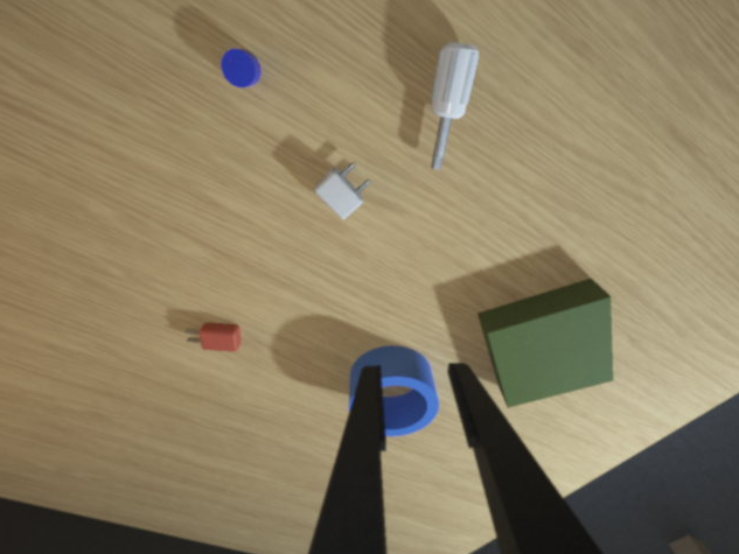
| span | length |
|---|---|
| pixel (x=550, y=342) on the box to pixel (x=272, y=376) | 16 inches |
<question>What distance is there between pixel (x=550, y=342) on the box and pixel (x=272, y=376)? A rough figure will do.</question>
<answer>16 inches.</answer>
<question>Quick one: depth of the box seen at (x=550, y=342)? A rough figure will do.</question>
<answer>Around 18 inches.</answer>
